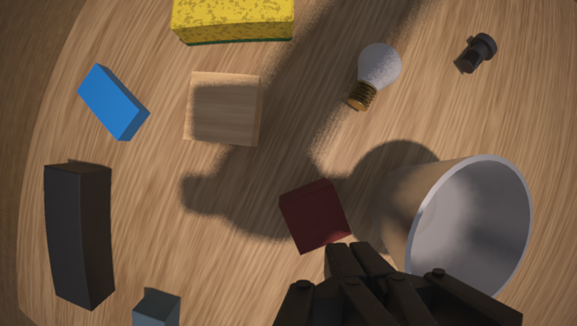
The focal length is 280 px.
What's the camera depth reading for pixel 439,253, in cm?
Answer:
It's roughly 17.6 cm from the lens.
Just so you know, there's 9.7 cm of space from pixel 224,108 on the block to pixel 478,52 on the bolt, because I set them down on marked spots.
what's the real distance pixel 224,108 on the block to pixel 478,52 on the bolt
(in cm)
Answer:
Straight line: 9.7 cm.
